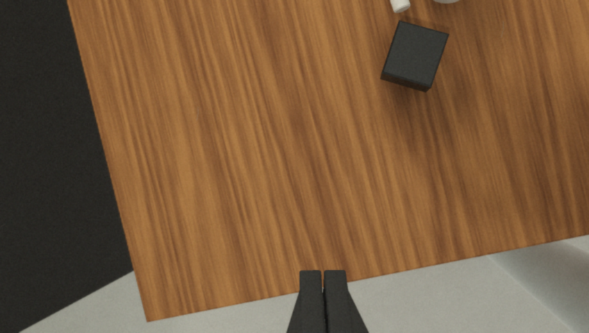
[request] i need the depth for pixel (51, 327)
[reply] Approximately 44.3 inches
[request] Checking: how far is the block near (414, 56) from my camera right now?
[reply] Approximately 13.1 inches
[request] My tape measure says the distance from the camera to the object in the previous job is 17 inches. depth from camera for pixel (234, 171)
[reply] Approximately 15.4 inches
